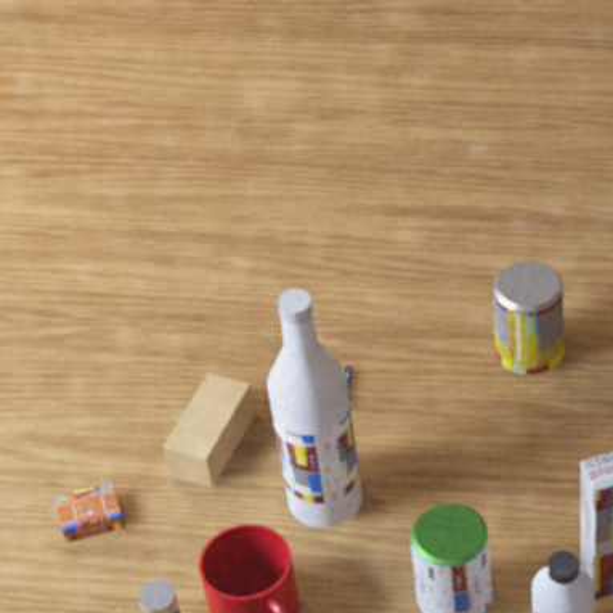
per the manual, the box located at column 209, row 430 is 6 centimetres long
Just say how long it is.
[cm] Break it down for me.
Actual span ≈ 6.0 cm (as stated)
No estimate is needed, so the answer is 6.0 cm.
